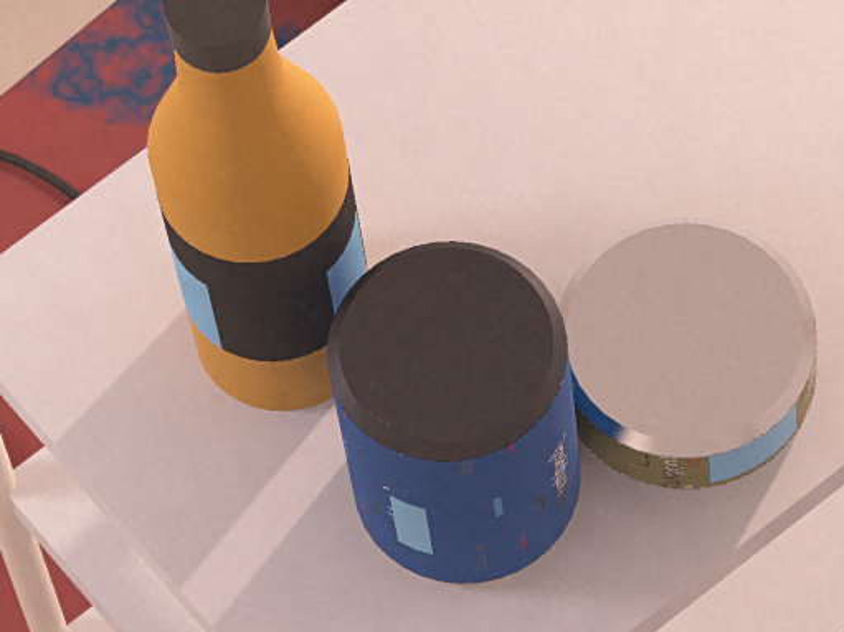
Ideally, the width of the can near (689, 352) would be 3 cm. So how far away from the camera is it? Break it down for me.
True span ≈ 7.9 cm
Endpoints: (571, 369), (814, 335)
Span in the image = √((814 - 571)² + (369 - 335)²) = 245 px
Focal length ≈ 5610 px
Depth = focal length × true span / span in the image = 5610 × 7.9 / 245 = 180.9 cm
